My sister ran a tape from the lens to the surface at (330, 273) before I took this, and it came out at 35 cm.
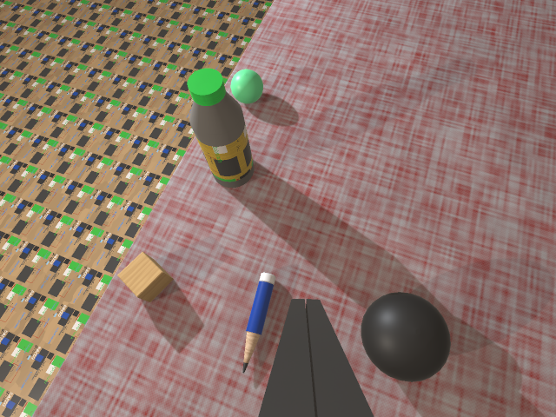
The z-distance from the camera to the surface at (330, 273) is 35 cm.
